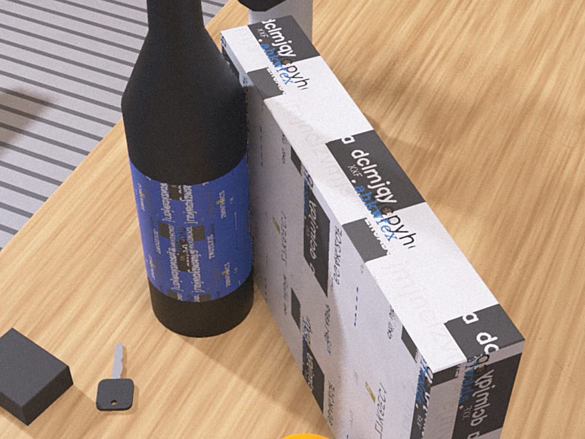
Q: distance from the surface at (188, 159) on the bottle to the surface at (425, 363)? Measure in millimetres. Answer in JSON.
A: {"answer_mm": 209}
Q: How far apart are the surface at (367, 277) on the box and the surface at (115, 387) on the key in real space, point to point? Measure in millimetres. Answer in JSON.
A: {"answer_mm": 252}
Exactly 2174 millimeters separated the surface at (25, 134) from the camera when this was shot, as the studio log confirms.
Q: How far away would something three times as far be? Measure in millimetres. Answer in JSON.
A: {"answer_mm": 6522}
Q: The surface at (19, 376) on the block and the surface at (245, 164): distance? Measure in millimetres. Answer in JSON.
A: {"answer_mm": 208}
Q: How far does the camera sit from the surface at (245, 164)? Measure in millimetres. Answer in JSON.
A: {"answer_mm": 646}
